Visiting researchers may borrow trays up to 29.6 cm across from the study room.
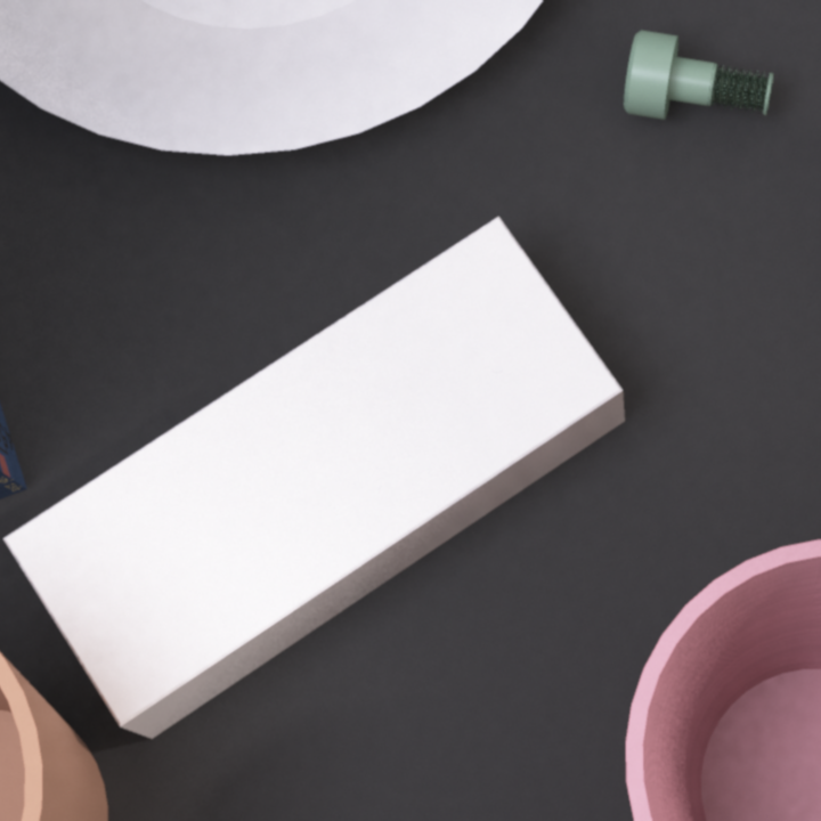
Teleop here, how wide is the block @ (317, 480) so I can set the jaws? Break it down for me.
Depth: about 43.4 cm
Edge pixels: (251, 377), (386, 580)
Size in pixels = sqrt((386 - 251)^2 + (580 - 377)^2) = 244 px
Focal length: about 2050 px
True size = depth * size in pixels / focal length = 43.4 * 244 / 2050 = 5.2 cm
